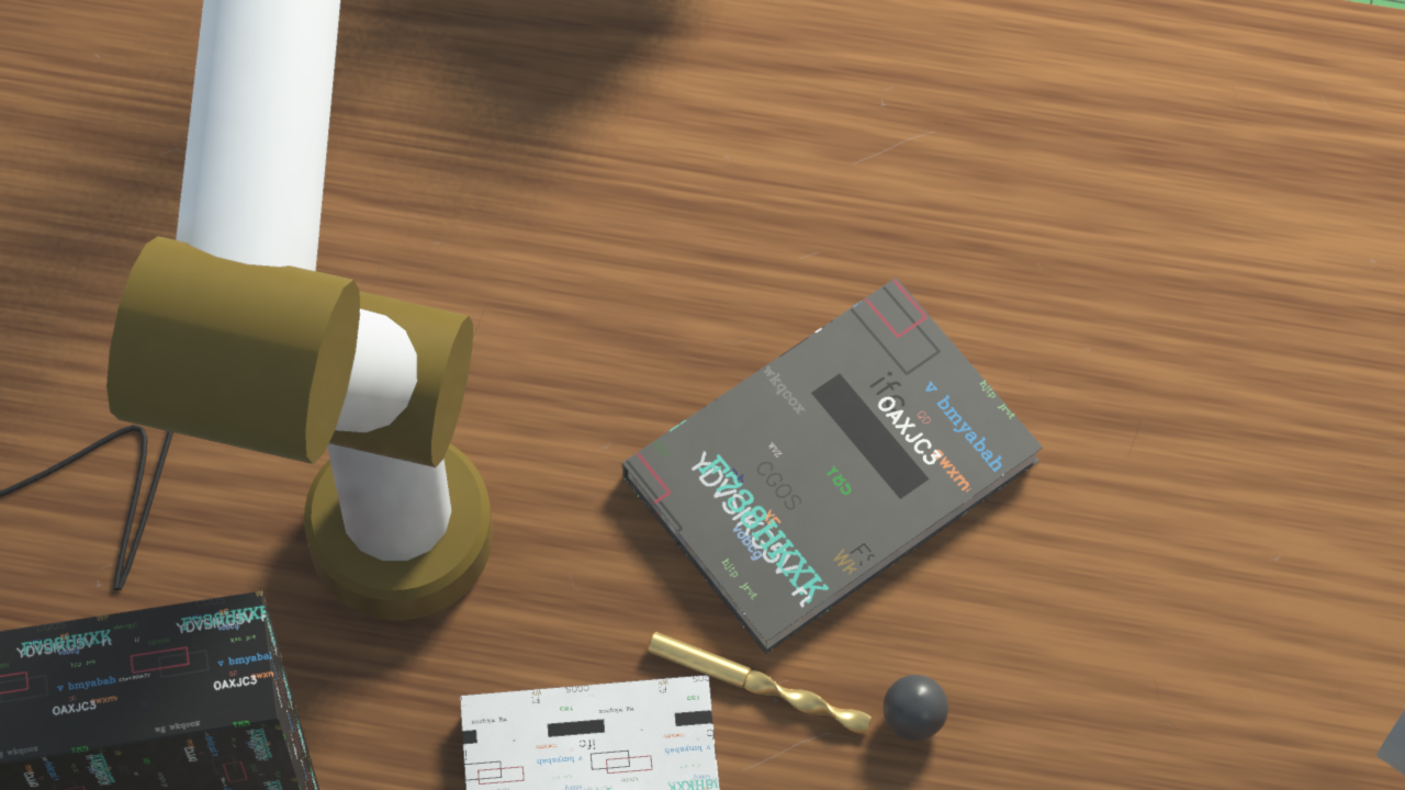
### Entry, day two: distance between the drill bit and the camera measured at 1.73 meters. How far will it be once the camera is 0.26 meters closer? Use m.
1.47

